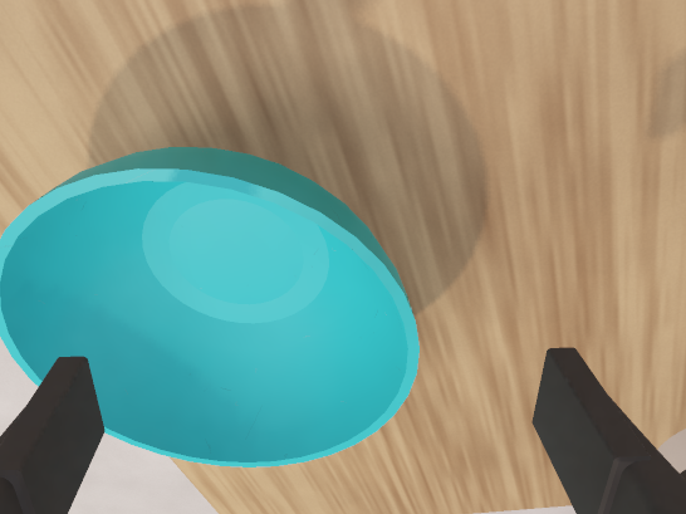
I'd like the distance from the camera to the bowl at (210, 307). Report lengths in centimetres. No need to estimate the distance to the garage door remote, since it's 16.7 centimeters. 20.2 centimeters
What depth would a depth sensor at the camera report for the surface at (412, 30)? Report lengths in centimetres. 14.4 centimeters
